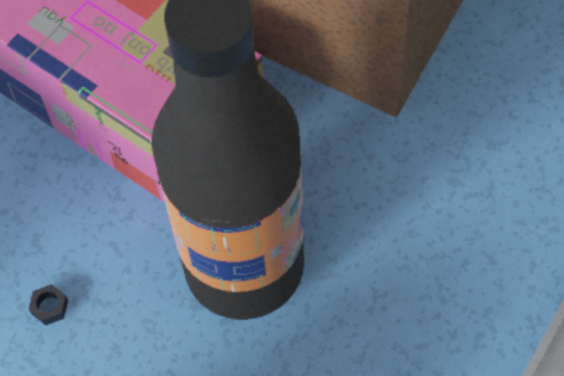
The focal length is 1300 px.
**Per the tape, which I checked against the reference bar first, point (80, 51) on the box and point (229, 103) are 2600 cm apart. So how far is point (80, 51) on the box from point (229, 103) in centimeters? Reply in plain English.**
That 2600 cm doesn't fit this picture. I'd estimate 17.2 cm.

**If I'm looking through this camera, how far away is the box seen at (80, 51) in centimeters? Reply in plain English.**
It's about 62.4 cm away.

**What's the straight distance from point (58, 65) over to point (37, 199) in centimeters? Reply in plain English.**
Around 8.5 cm.

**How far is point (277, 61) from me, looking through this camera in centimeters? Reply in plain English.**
I'd say 70.2 cm.

